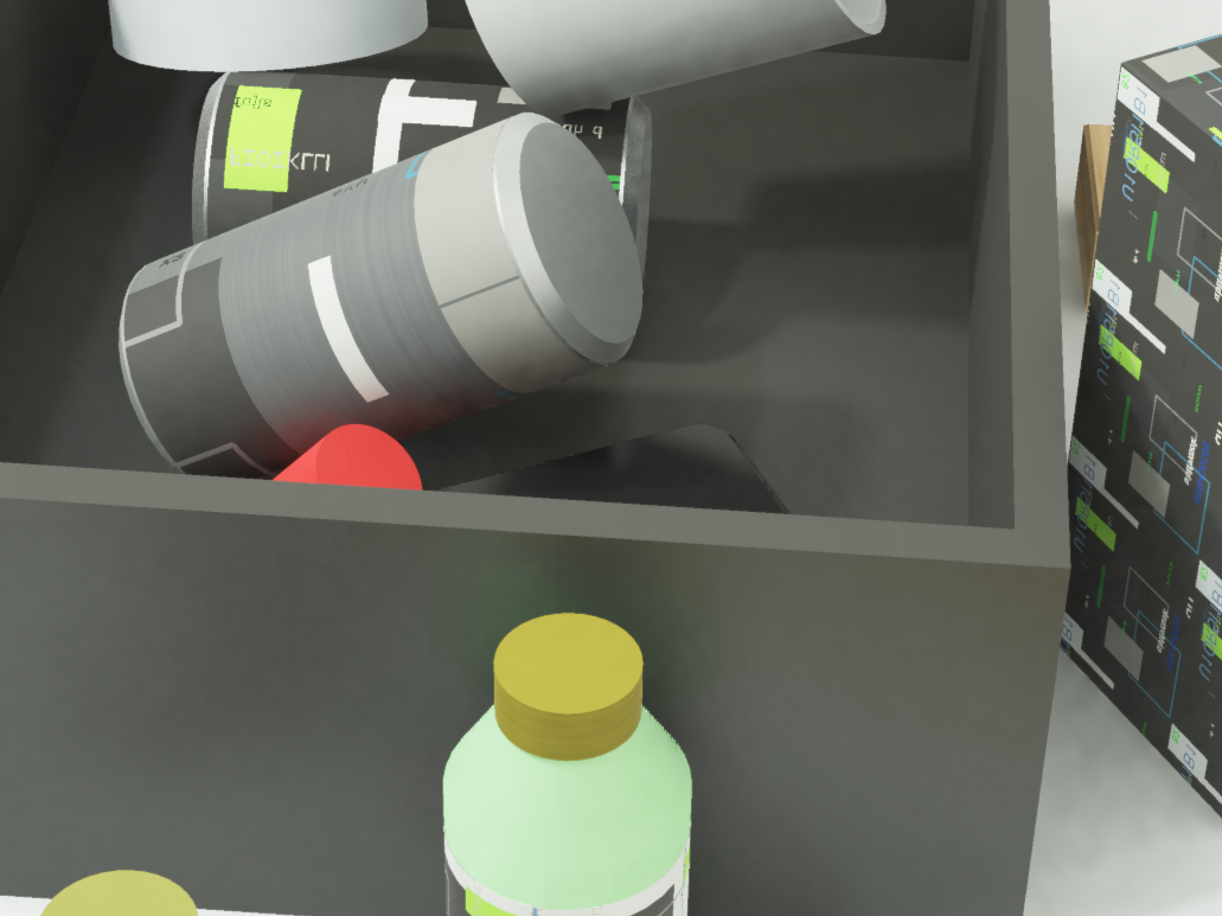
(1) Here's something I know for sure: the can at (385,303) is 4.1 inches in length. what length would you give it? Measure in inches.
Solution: The answer is 4.1 inches.
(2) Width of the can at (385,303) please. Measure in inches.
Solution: 2 inches
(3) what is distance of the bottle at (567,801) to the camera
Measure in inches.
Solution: That's 19.6 inches.
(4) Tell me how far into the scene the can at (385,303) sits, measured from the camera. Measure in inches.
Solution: It's 23.7 inches away.
